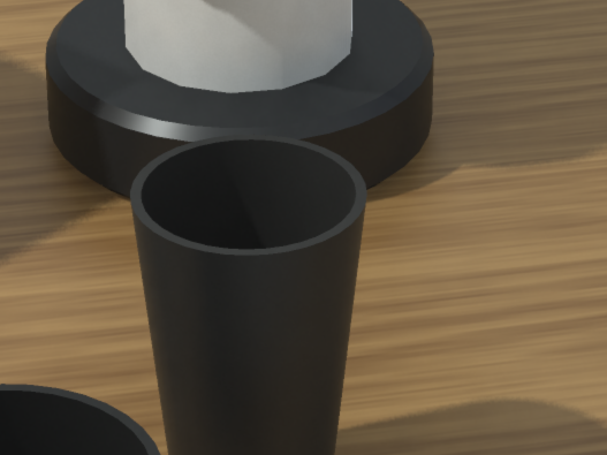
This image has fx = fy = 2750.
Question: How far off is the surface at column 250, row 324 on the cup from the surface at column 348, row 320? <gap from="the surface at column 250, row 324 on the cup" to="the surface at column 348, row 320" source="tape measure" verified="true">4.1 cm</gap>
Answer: 4.1 cm

